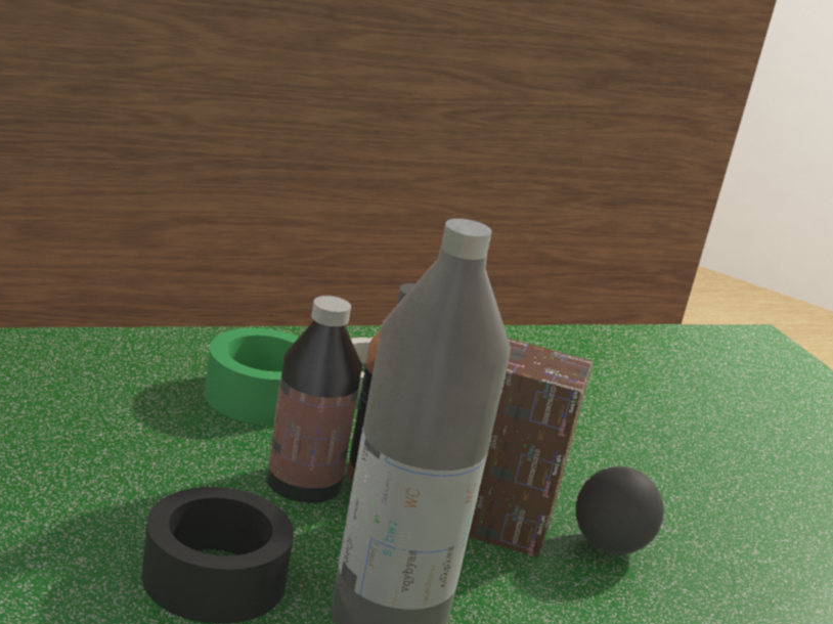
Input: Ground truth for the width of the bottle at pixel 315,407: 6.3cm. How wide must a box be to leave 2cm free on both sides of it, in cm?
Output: 10.3cm
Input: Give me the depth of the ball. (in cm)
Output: 105.2cm
